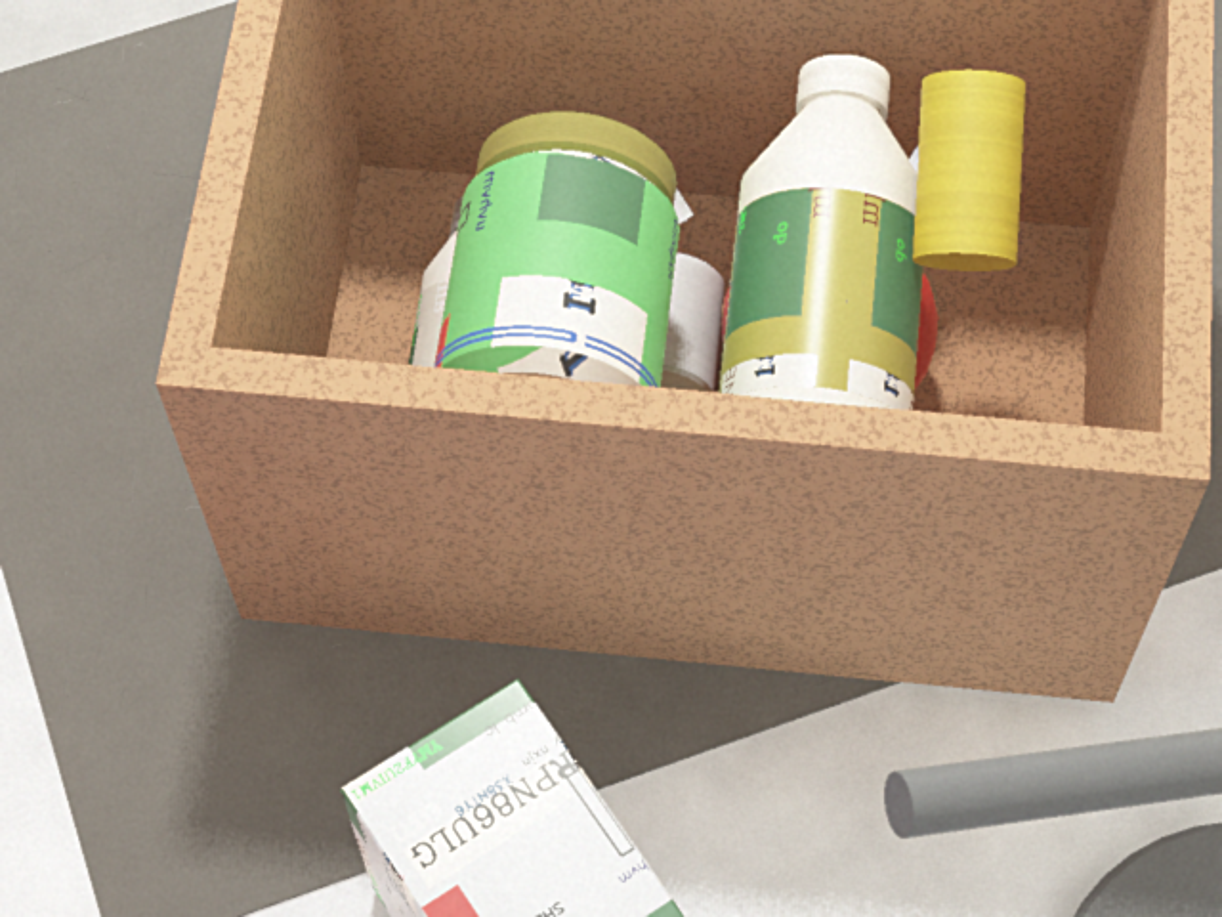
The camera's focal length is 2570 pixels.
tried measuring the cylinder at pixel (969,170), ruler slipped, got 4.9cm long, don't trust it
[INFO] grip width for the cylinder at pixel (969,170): 3.1cm
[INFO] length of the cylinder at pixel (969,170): 6.1cm
